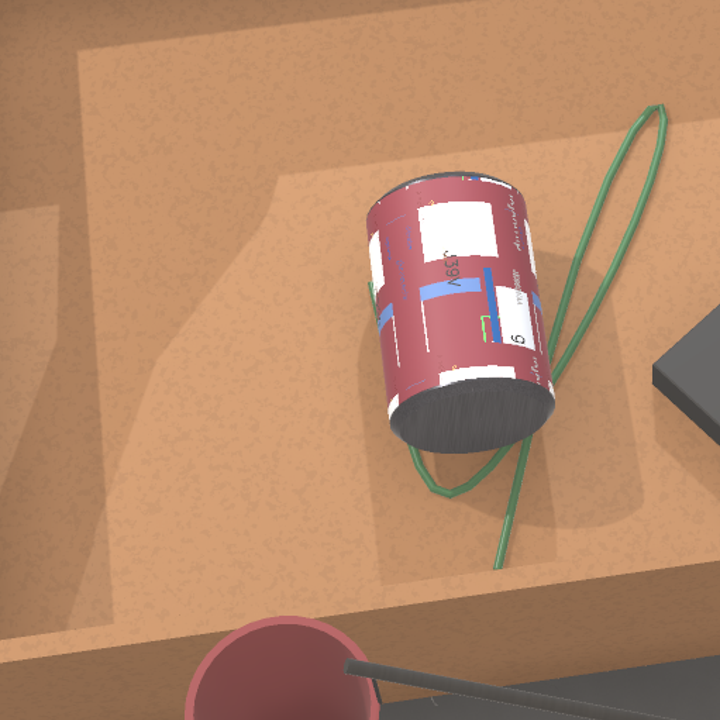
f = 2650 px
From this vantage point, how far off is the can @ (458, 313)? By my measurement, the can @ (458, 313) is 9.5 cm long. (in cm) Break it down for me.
Physical span ~ 9.5 cm (from the question)
Edges: (438, 174), (478, 452)
Span in pixels = sqrt((478 - 438)**2 + (452 - 174)**2) = 281 px
Distance from the camera = focal length * physical span / span in pixels = 2650 * 9.5 / 281 = 89.6 cm
